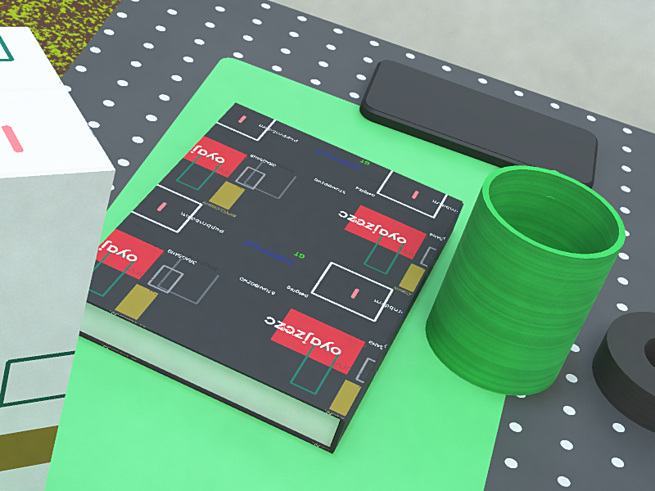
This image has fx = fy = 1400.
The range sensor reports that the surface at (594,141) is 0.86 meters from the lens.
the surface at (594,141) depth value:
0.86 meters
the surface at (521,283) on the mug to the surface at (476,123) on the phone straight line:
0.24 meters
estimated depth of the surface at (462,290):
0.64 meters
